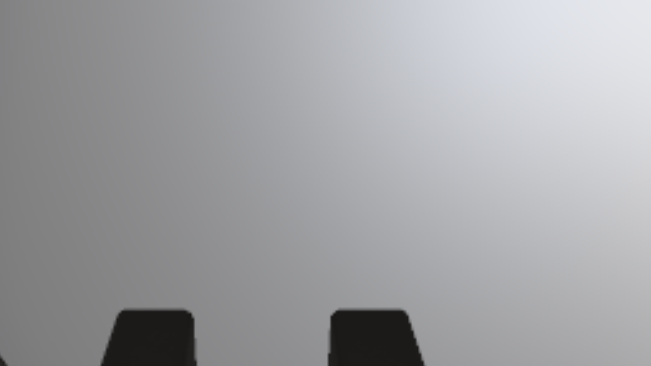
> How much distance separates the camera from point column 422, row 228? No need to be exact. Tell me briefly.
I'd estimate 13 centimetres.
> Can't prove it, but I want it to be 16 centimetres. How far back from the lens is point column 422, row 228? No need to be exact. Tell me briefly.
Maybe 13 centimetres.
